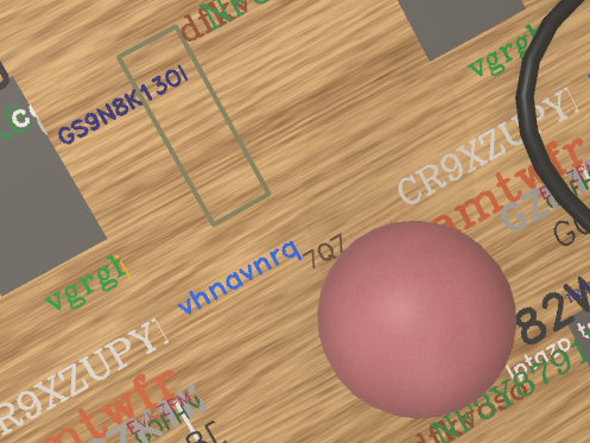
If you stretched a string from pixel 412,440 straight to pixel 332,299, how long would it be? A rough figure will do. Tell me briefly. I get 7 centimeters.
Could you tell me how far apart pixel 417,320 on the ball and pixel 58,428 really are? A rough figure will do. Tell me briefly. It's about 13 centimeters.
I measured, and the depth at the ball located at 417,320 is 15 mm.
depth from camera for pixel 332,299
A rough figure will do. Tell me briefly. Roughly 17 centimeters from the viewpoint.
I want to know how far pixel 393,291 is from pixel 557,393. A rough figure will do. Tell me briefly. About 10 centimeters apart.
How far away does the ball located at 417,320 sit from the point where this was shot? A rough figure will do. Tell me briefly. Roughly 15 centimeters. The 15 mm figure must have the wrong number or unit.
